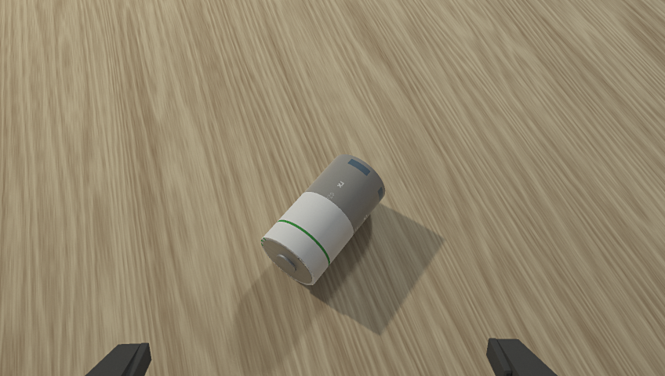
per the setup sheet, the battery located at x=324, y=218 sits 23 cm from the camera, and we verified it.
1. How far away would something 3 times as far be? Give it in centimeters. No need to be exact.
69 cm
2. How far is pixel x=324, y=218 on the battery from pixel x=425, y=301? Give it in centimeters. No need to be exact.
Around 6 cm
